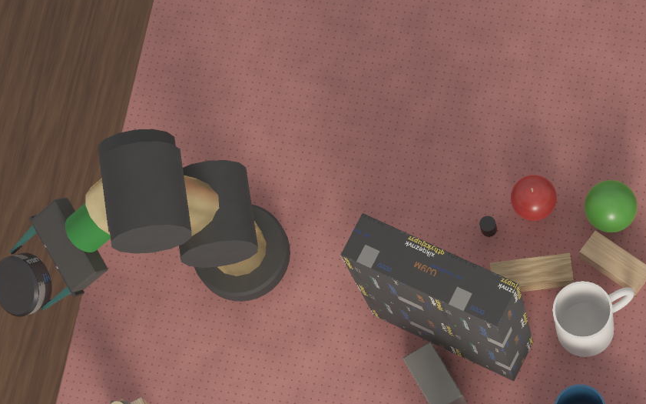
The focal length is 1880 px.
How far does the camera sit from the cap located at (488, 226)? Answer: 2.57 m.
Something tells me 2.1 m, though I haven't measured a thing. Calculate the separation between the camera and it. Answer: 2.57 m.
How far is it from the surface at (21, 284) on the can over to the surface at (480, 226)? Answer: 0.63 m.
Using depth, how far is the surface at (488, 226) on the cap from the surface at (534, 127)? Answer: 0.17 m.
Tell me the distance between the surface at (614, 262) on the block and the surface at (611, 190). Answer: 0.1 m.
